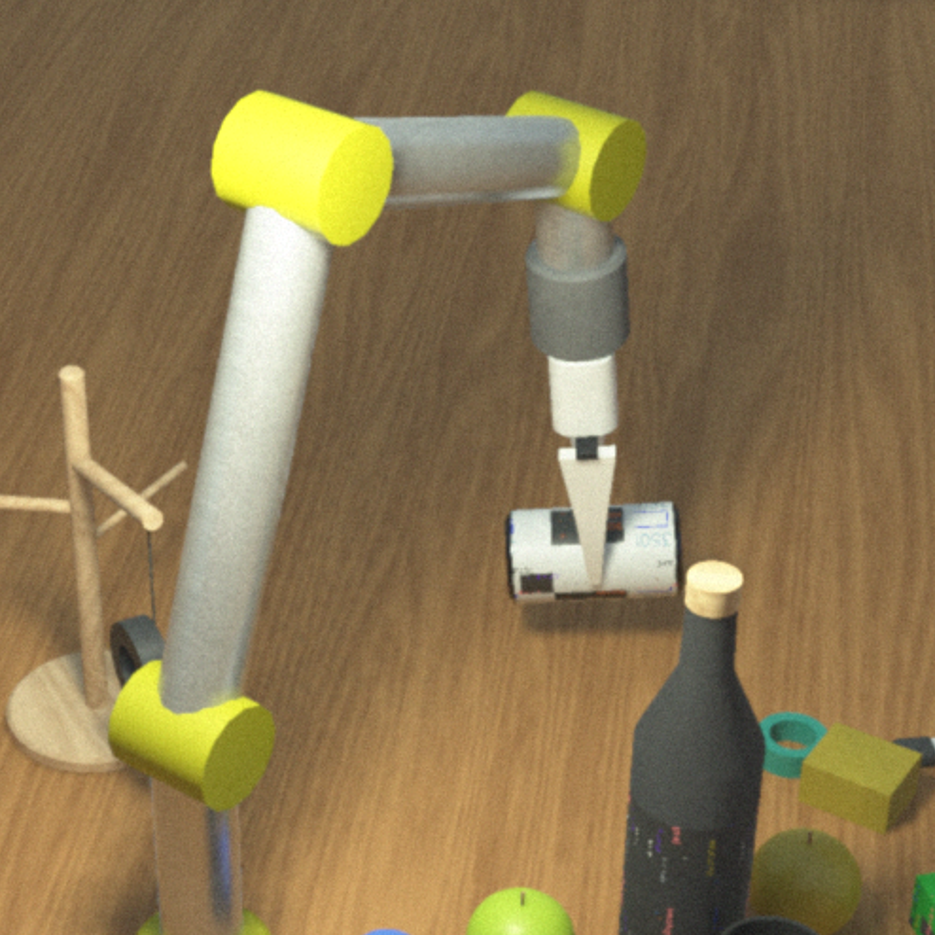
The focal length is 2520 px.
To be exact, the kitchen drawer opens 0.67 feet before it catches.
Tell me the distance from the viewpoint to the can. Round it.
6 feet

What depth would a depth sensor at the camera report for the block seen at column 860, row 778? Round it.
5 feet

